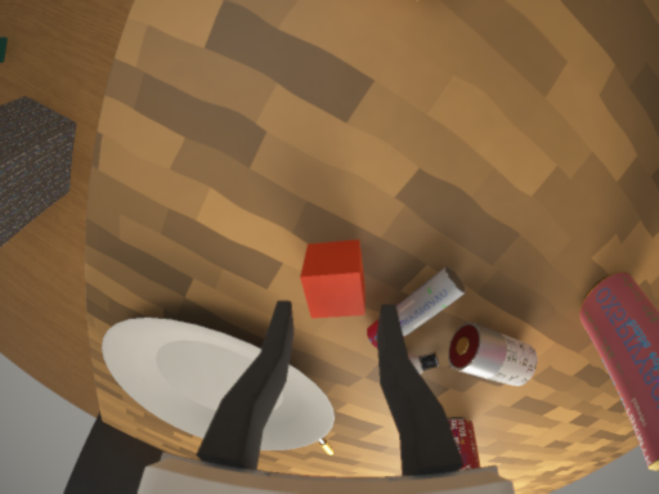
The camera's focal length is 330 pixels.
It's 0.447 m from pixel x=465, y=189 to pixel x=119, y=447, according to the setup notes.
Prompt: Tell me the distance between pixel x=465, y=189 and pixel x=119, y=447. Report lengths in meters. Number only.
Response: 0.447

